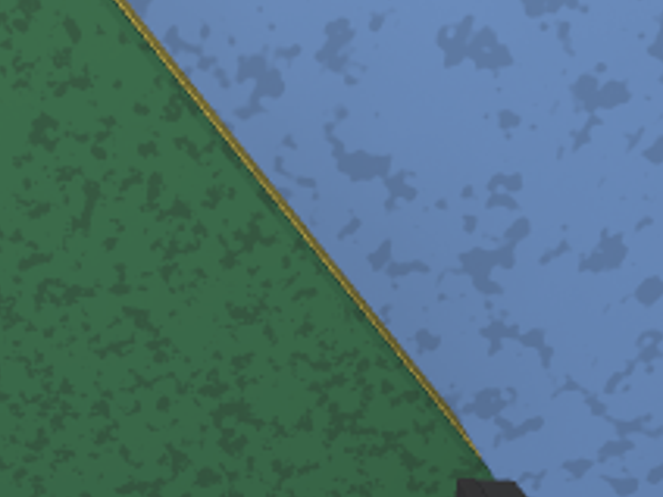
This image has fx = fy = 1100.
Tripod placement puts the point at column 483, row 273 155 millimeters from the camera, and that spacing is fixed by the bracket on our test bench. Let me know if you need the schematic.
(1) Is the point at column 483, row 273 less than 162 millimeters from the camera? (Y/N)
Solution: Y
